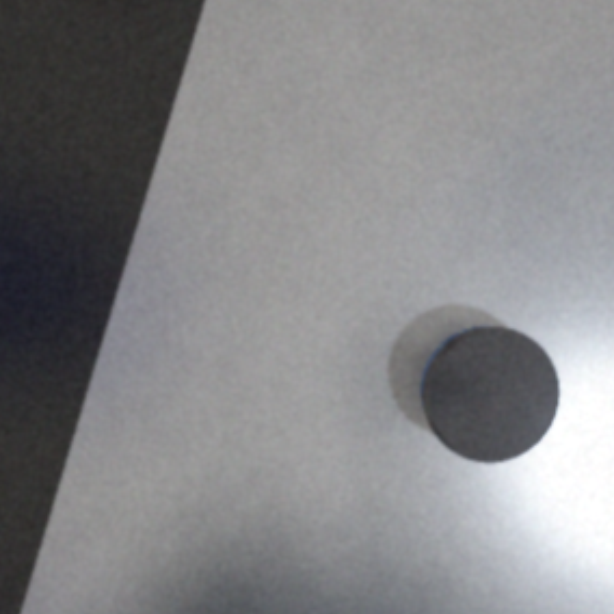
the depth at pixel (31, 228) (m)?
~1.124 m
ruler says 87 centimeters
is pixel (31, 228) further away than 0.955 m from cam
No
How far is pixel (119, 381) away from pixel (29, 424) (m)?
~0.67 m
